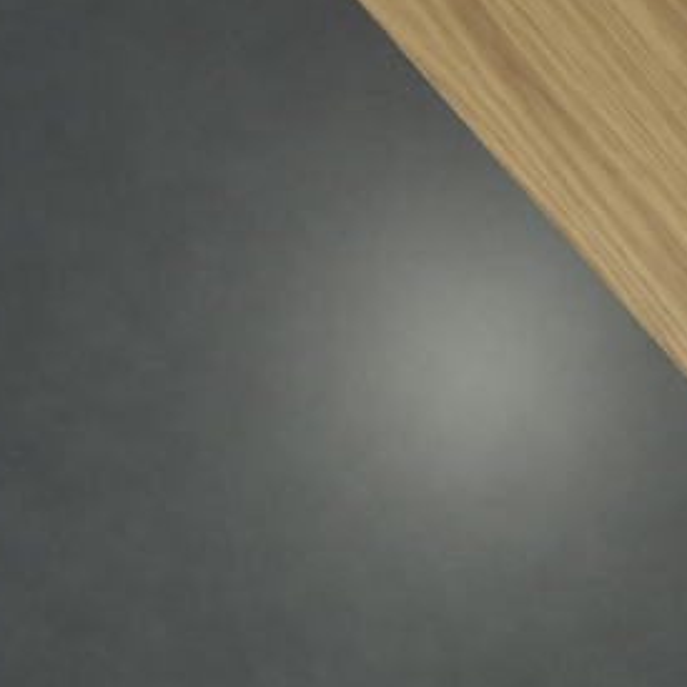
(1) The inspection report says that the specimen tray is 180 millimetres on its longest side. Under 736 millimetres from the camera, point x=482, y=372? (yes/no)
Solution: no
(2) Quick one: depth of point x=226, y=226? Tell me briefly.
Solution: Point x=226, y=226 sits about 1124 millimetres away.
